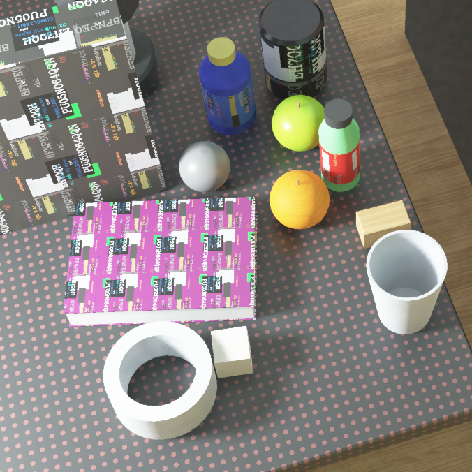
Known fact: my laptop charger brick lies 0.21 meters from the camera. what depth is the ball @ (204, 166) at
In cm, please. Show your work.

Real span: about 5.6 cm
Edge pixels: (179, 166), (230, 166)
Span in pixels = 230 - 179 = 51 px
Focal length: about 1210 px
Distance from the camera = focal length * real span / span in pixels = 1210 * 5.6 / 51 = 132.9 cm
